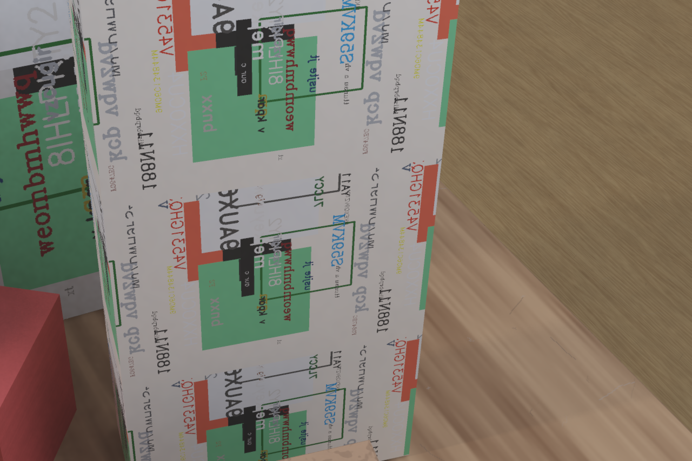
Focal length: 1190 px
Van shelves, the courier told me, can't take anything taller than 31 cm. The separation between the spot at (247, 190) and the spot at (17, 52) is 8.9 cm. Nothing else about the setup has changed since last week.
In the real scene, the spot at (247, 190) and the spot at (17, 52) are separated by 8.9 cm, point to point.
